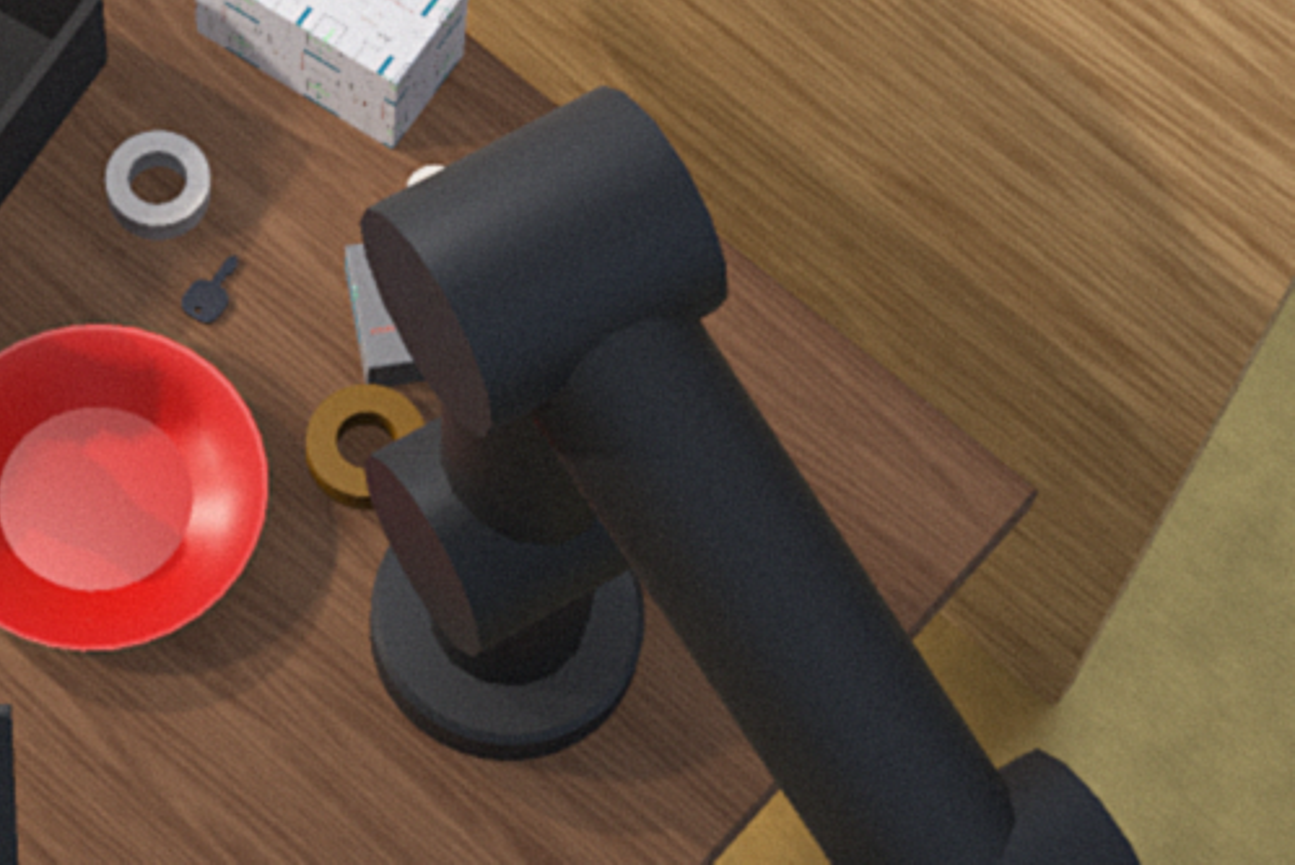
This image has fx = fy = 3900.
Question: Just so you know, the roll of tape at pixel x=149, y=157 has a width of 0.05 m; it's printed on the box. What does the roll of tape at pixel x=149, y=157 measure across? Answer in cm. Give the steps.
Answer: Physical size ≈ 5.0 cm (your figure)
So the width is 5.0 cm.
